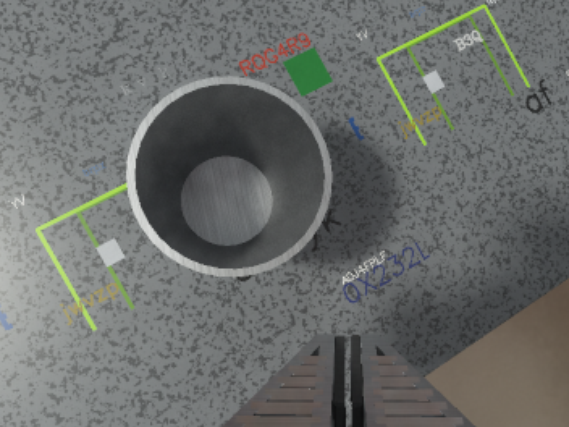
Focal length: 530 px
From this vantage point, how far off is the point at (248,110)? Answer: It's about 22.7cm away.
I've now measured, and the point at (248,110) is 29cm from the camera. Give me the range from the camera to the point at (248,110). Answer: It's 29cm.
